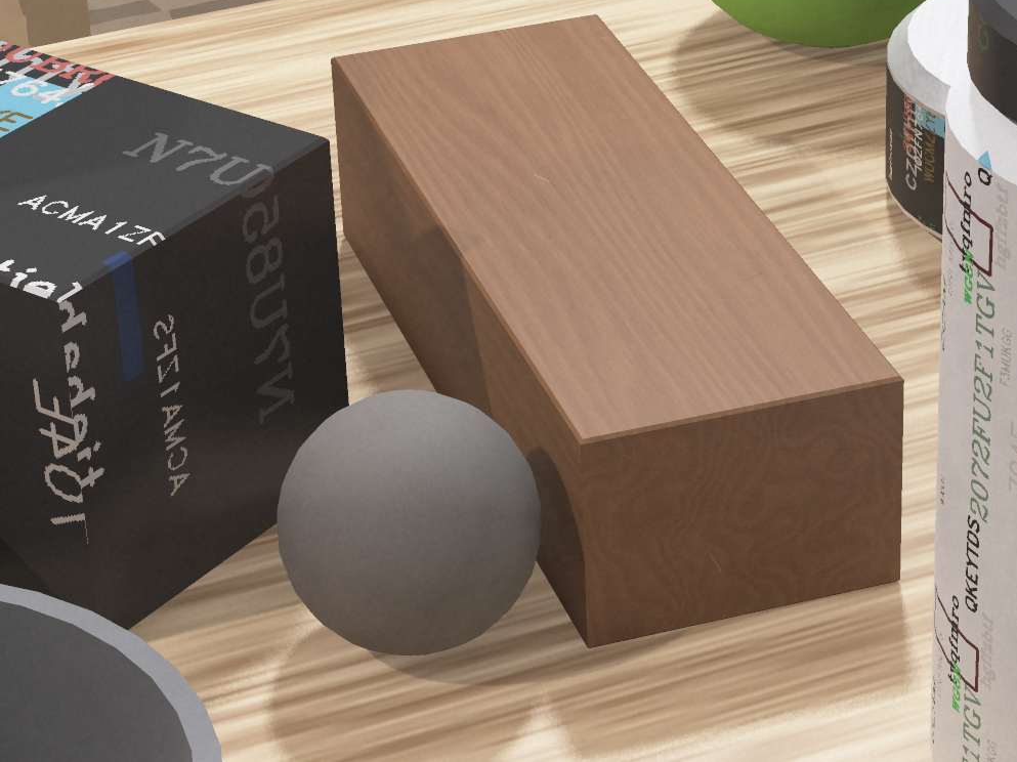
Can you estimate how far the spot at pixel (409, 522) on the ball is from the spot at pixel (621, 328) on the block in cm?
Close to 5.8 cm.
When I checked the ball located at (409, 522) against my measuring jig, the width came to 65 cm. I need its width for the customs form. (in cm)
That 65 cm doesn't fit this picture. I'd estimate 4.2 cm.
